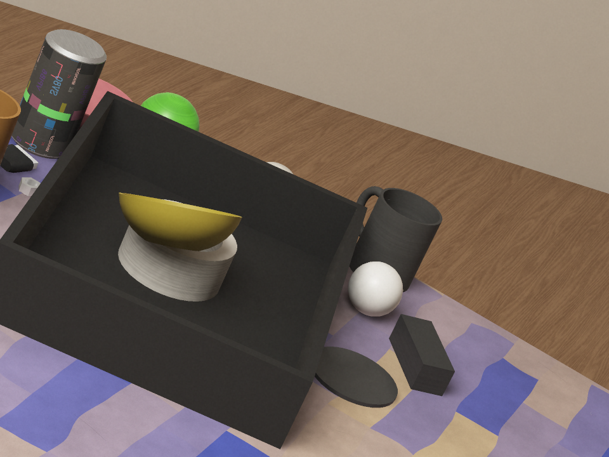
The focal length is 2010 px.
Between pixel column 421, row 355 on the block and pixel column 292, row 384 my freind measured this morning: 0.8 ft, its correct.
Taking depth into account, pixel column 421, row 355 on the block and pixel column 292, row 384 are 0.8 ft apart.
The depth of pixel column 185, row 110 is 6.8 ft.
